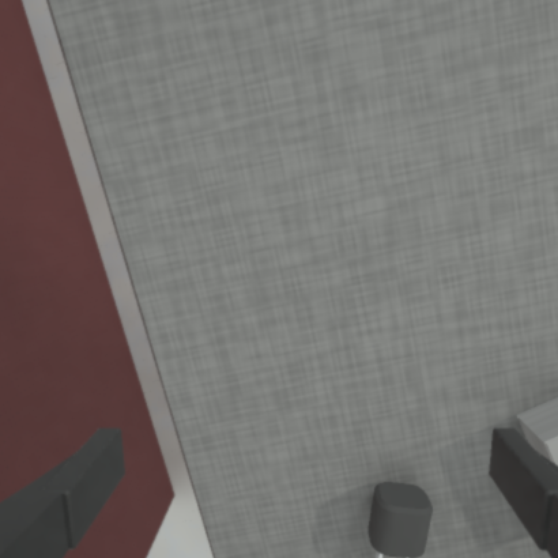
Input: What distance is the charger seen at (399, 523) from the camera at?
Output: approximately 0.204 m
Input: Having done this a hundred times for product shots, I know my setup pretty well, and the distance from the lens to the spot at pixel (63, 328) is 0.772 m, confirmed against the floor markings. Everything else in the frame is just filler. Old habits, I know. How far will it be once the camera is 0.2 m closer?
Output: 0.572 m
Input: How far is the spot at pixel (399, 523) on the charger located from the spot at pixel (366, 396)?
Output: approximately 0.056 m
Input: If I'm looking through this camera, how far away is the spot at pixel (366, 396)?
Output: approximately 0.221 m
